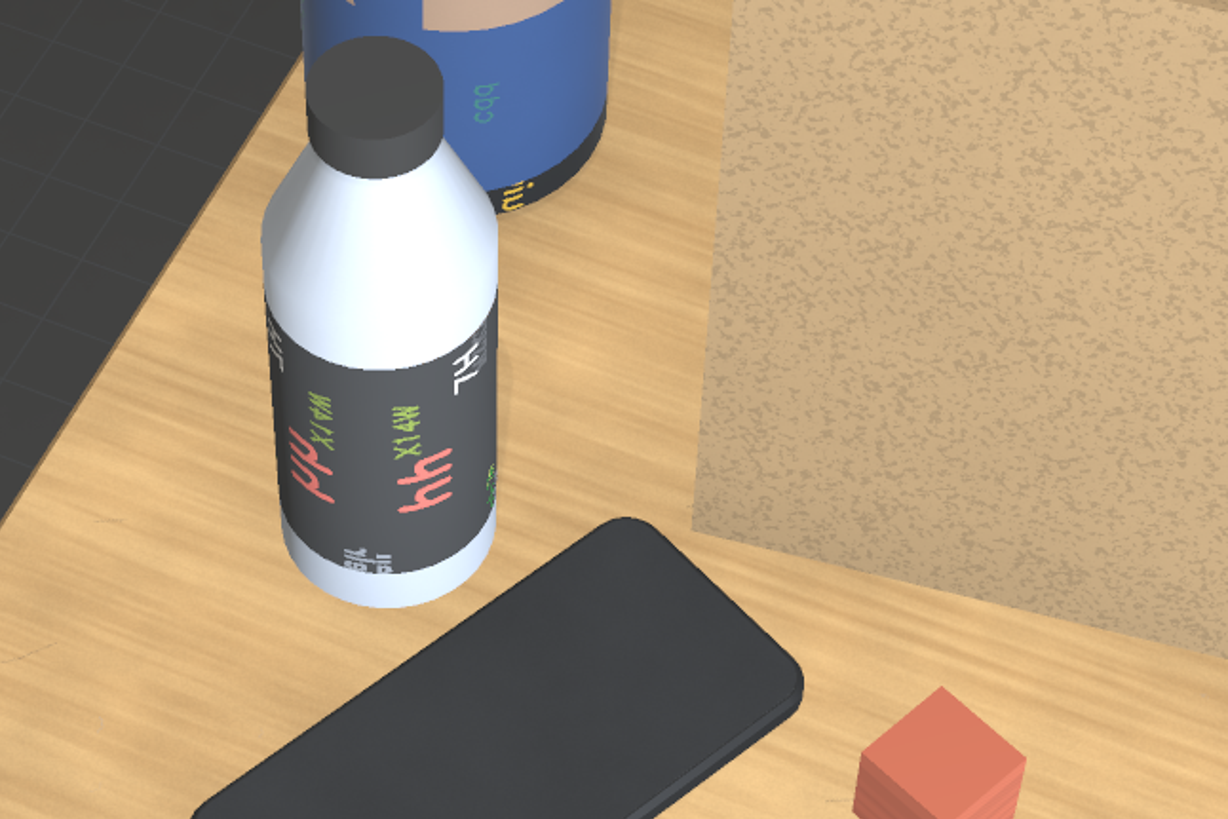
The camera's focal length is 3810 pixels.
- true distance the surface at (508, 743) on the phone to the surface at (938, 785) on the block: 103 millimetres.
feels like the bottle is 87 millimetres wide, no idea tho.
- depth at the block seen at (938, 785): 874 millimetres.
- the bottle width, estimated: 53 millimetres.
